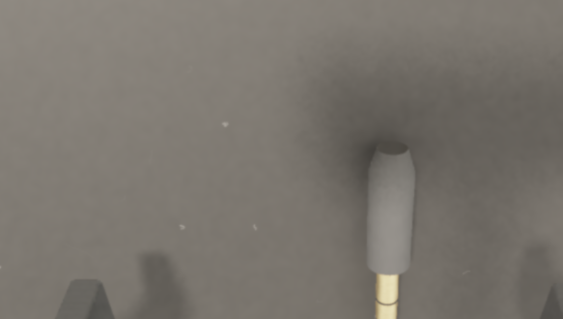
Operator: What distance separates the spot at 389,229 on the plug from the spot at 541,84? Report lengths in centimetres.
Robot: 5.6 centimetres
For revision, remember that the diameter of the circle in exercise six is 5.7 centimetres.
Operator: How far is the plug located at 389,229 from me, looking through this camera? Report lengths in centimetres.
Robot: 15.9 centimetres
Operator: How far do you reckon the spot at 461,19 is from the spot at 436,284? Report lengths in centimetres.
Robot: 8.3 centimetres
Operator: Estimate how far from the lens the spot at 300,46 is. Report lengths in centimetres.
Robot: 14.7 centimetres
